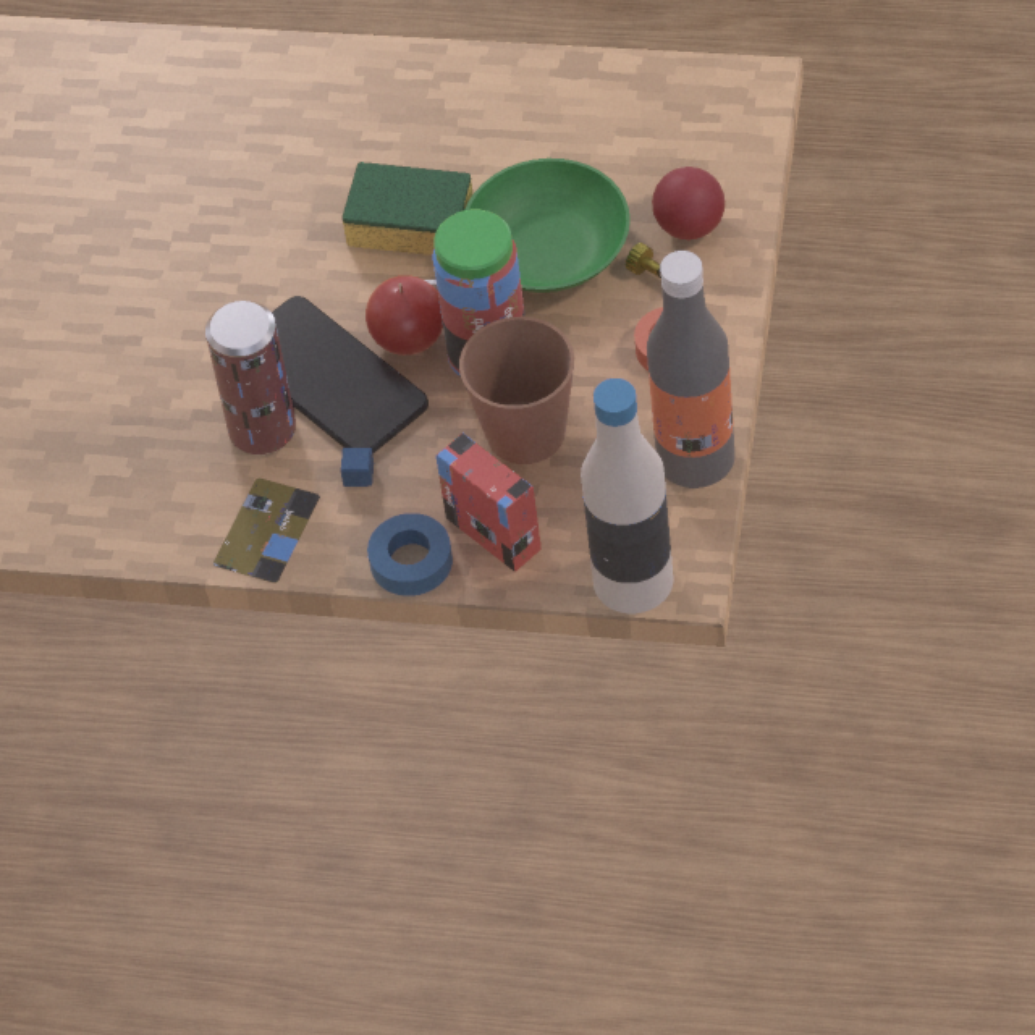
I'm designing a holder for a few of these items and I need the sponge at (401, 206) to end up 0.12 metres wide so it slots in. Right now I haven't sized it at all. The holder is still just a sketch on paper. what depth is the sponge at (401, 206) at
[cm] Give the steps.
Actual size ≈ 8.6 cm
Opposite edges: (346, 203), (452, 214)
Apparent size = sqrt((452 - 346)^2 + (214 - 203)^2) = 107 px
Focal length ≈ 4180 px
Depth = focal length * actual size / apparent size = 4180 * 8.6 / 107 = 336.0 cm
